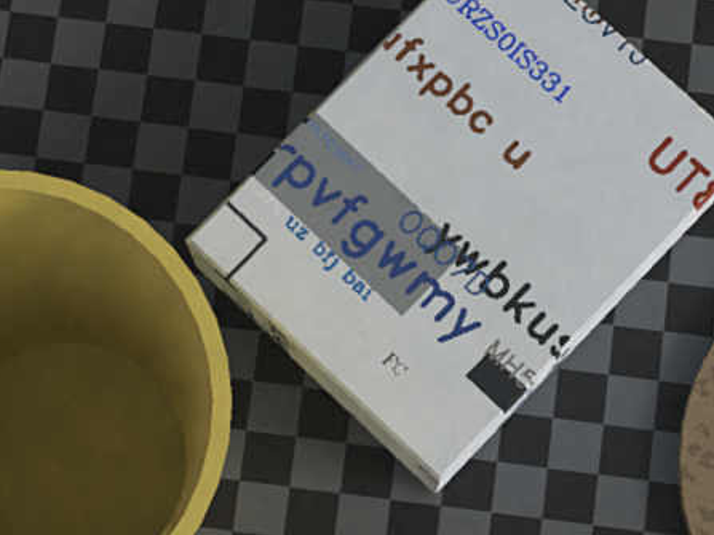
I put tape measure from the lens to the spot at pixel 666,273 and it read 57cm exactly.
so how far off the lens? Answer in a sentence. In camera coordinates, the spot at pixel 666,273 has a depth of 57cm.
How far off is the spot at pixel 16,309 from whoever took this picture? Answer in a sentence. The depth of the spot at pixel 16,309 is 53cm.
